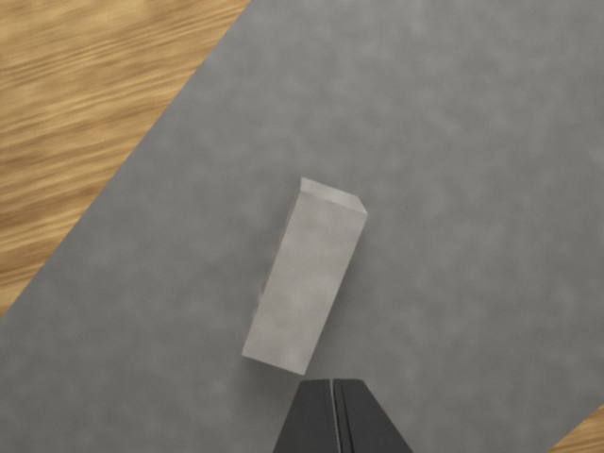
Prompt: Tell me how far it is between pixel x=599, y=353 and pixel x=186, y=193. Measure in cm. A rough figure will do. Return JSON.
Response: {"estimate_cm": 25}

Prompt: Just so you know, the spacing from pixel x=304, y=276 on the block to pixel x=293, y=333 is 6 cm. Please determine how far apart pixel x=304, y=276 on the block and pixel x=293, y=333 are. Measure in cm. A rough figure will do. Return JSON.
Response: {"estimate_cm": 6}

